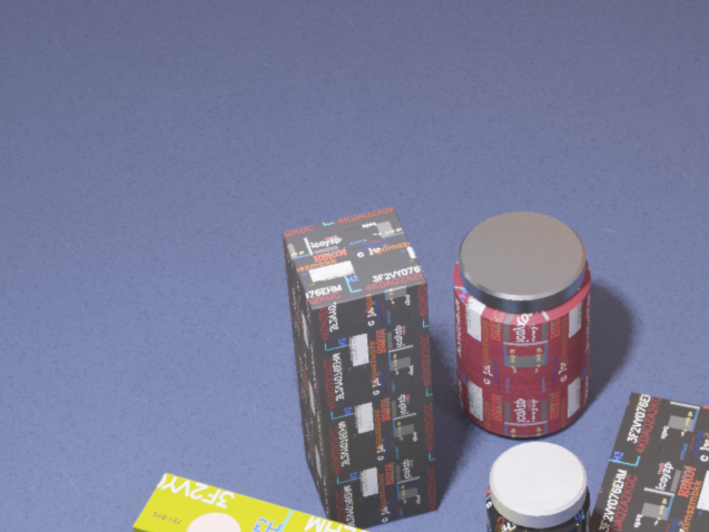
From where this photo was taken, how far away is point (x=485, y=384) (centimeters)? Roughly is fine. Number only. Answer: 146
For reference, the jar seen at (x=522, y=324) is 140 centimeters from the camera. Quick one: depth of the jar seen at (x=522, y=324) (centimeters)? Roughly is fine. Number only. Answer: 140
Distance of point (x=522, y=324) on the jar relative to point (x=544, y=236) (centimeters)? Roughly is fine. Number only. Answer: 6
